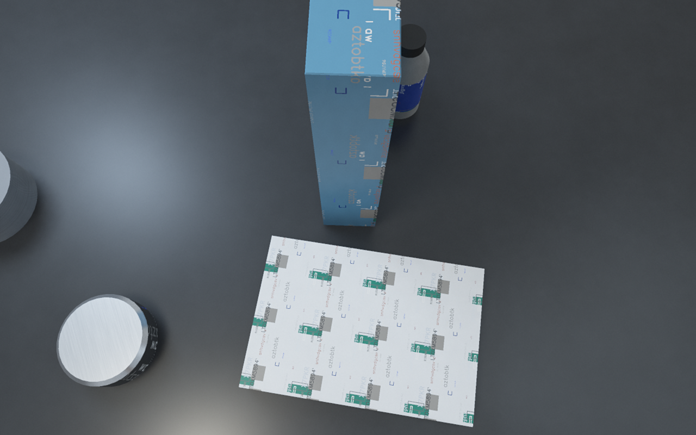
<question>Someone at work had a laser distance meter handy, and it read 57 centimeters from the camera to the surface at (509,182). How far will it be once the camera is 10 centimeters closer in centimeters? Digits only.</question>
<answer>47</answer>
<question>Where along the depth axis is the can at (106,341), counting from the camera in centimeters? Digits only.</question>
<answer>47.6</answer>
